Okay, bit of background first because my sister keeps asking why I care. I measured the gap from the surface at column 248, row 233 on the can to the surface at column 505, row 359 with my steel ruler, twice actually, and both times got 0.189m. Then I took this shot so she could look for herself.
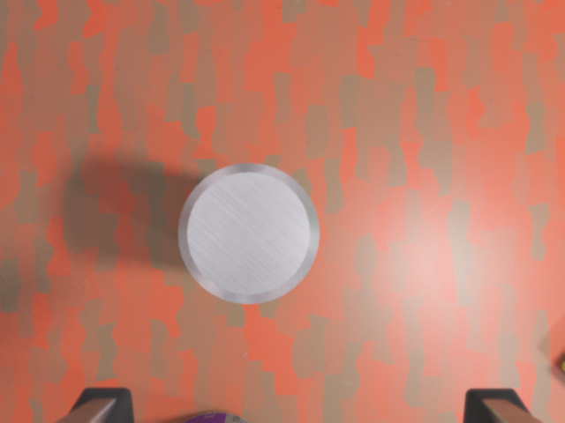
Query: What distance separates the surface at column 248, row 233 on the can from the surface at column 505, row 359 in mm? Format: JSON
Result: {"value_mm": 189}
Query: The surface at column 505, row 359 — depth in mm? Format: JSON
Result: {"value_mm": 276}
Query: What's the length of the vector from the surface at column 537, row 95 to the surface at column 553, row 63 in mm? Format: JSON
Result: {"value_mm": 21}
